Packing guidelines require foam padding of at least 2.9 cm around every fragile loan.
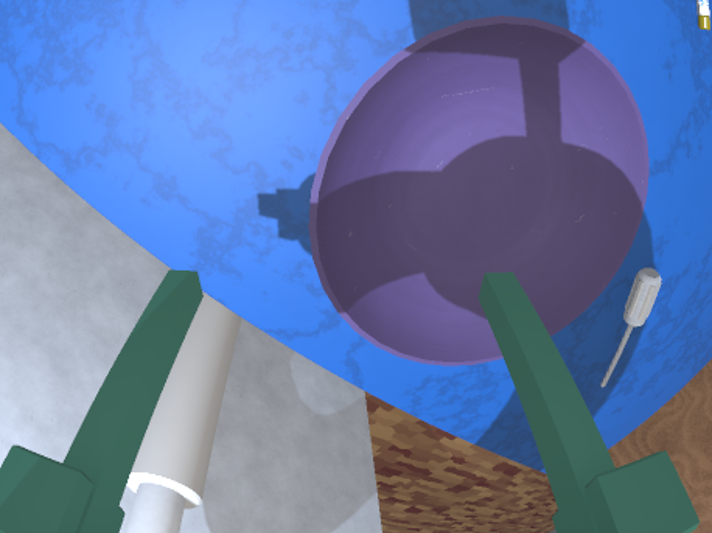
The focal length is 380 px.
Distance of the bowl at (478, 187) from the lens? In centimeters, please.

around 19.3 cm

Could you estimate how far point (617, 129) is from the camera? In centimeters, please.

around 15.3 cm

